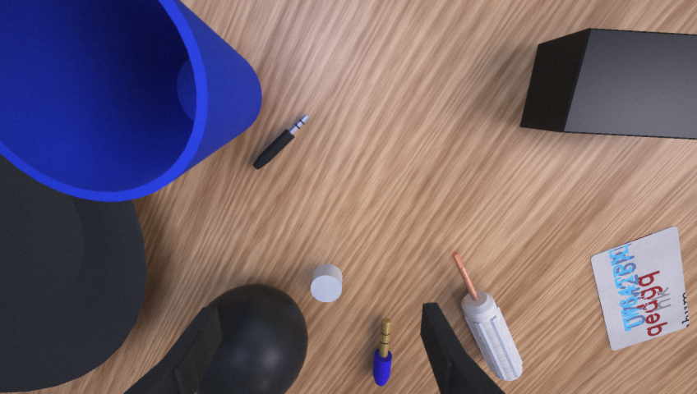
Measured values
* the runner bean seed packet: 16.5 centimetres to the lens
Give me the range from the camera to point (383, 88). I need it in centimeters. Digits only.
15.9
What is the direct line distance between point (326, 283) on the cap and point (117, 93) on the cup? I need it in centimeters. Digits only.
14
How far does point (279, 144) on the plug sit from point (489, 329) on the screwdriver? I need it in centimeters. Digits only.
17.1
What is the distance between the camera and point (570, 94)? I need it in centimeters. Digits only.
12.8
